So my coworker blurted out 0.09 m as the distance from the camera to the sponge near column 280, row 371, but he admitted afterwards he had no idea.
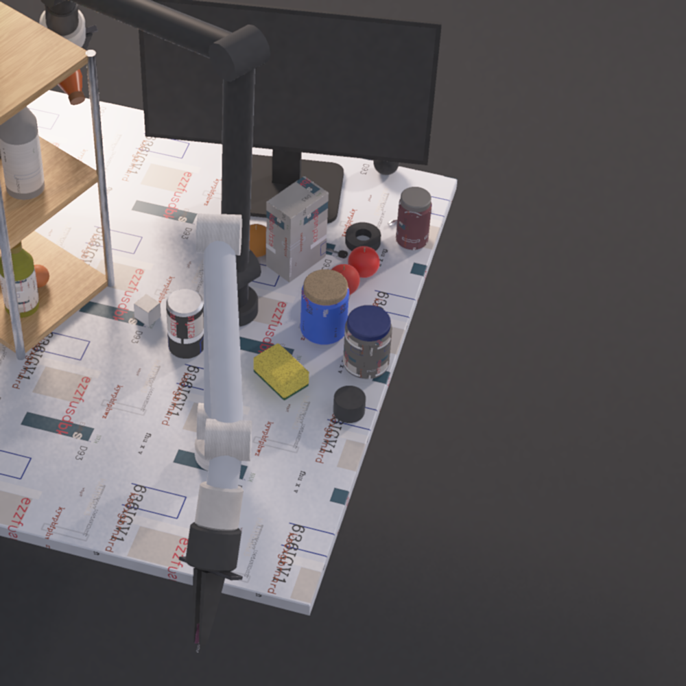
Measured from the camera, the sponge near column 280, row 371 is 3.14 m away.
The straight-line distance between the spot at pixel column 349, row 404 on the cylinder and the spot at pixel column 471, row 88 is 1.8 m.
